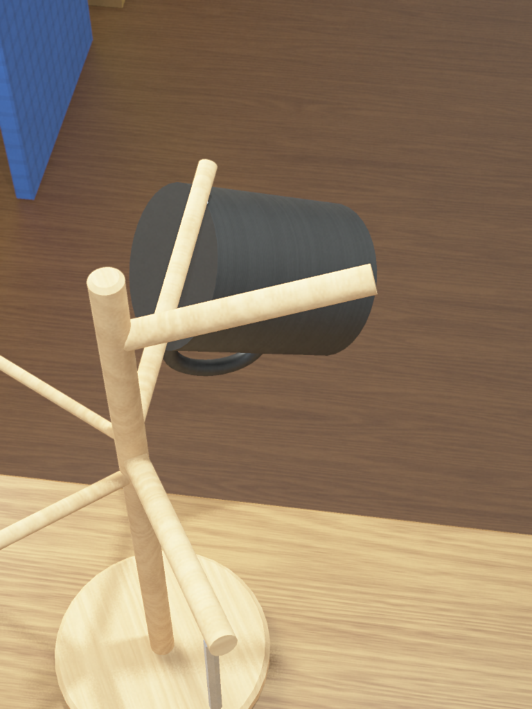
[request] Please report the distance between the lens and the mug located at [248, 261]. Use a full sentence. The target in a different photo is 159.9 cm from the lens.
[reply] Relative to the camera, the mug located at [248, 261] sits at a depth of 58.8 cm.
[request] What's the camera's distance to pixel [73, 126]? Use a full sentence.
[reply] The distance between the lens and pixel [73, 126] is 216.1 cm.
